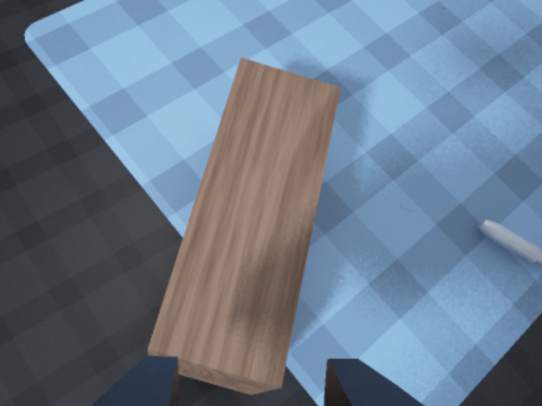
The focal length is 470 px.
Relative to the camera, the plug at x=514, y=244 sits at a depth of 0.265 m.
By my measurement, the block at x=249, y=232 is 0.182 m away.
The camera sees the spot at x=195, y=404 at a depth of 0.2 m.
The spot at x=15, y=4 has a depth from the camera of 0.268 m.
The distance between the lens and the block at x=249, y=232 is 0.182 m.
